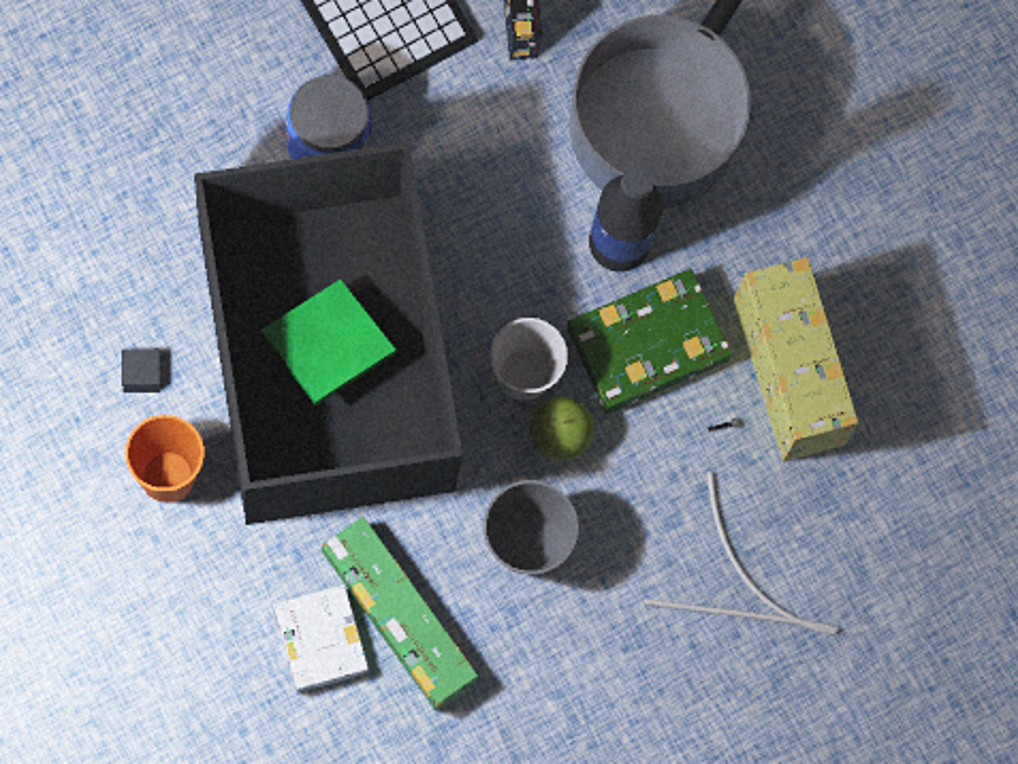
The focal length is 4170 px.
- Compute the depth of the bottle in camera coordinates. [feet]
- about 12.7 ft
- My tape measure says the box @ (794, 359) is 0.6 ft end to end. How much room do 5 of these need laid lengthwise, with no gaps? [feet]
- 3 ft
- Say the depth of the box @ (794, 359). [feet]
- about 12.9 ft
